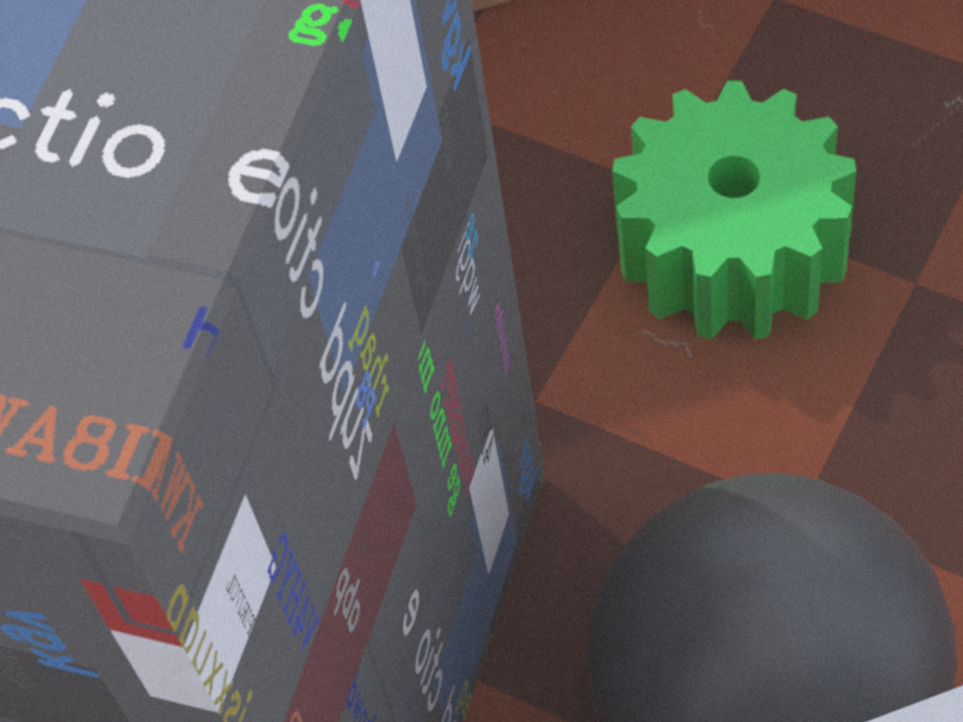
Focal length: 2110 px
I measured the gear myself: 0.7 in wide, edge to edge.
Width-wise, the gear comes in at 0.7 in.
